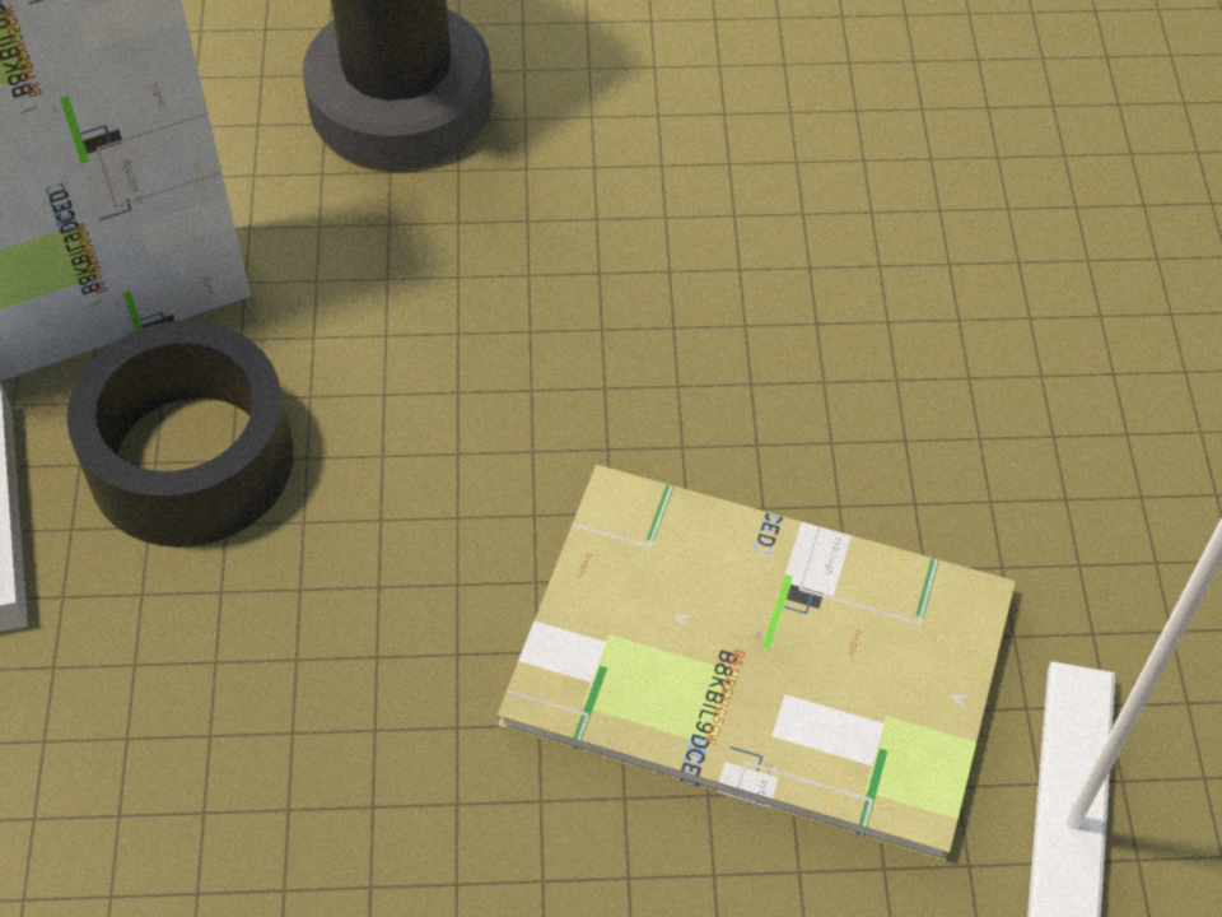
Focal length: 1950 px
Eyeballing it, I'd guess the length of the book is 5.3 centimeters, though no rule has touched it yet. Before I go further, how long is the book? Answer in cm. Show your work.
Depth ~ 91.6 cm
Edges: (546, 591), (980, 721)
Size in pixels = sqrt((980 - 546)**2 + (721 - 591)**2) = 453 px
Real size = depth * size in pixels / focal length = 91.6 * 453 / 1950 = 21.3 cm
